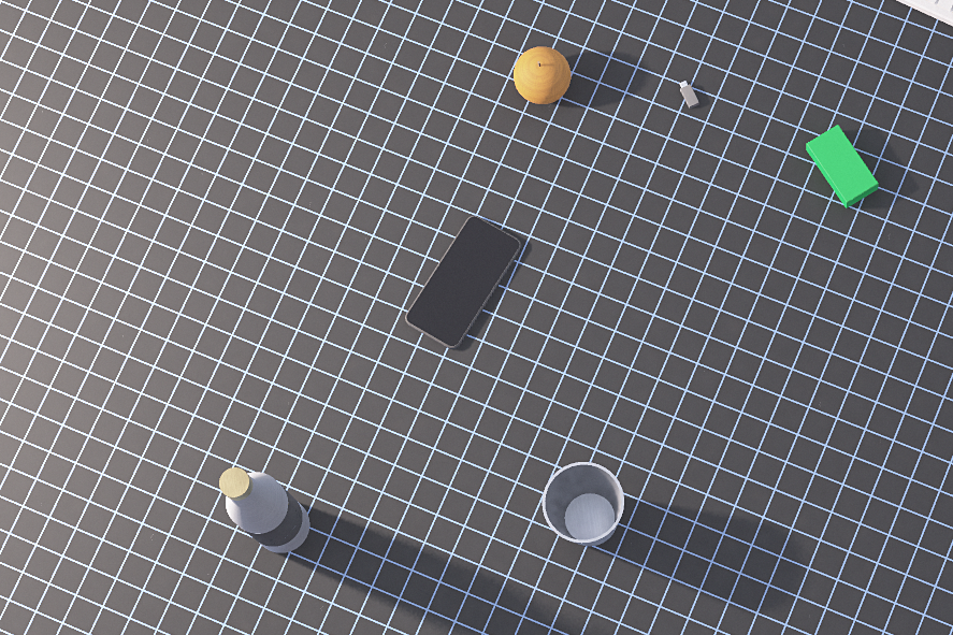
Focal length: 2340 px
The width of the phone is 7 cm.
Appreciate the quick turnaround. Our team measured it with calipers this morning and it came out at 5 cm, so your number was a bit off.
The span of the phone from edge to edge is 5 cm.
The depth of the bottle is 172 cm.
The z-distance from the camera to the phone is 187 cm.
